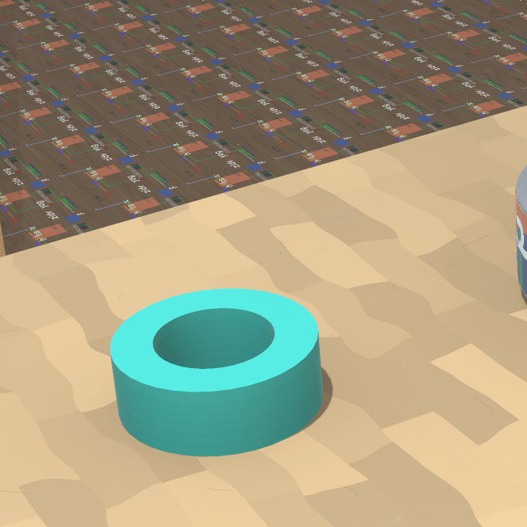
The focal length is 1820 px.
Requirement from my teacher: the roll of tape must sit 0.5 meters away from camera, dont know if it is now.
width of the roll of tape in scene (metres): 0.05
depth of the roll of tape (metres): 0.45
